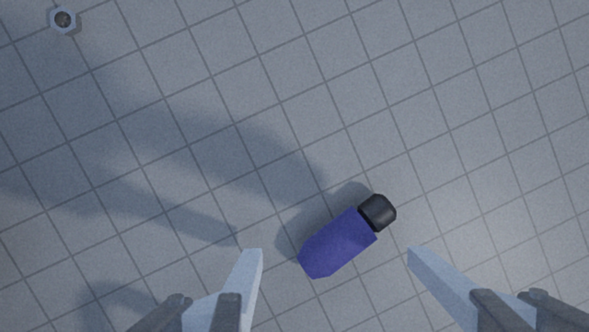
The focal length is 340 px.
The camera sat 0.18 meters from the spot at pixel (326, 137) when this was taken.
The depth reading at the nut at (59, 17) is 0.16 meters.
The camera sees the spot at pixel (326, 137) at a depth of 0.18 meters.
